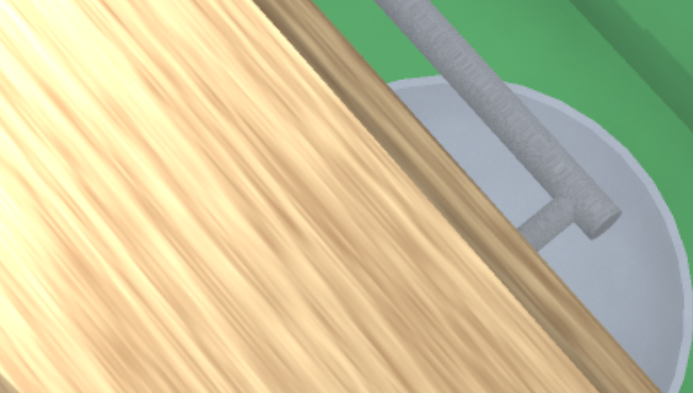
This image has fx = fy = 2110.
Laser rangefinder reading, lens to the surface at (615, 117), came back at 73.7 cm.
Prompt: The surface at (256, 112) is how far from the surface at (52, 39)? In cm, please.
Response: 4.9 cm

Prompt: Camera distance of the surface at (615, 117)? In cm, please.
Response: 73.7 cm

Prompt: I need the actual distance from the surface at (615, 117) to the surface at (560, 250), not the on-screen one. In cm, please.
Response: 5.5 cm

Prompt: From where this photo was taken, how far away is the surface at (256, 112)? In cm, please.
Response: 47.1 cm

